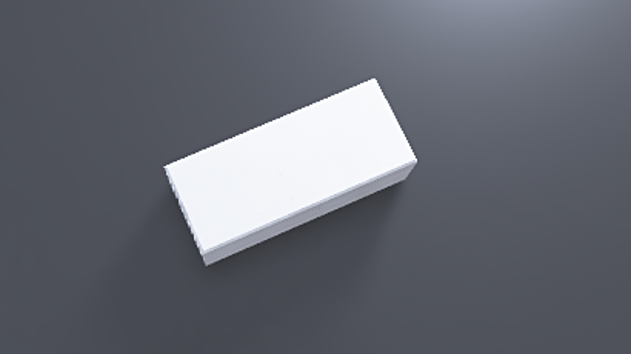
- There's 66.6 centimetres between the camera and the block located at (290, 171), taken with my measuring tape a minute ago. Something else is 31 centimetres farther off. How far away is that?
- 97.6 centimetres
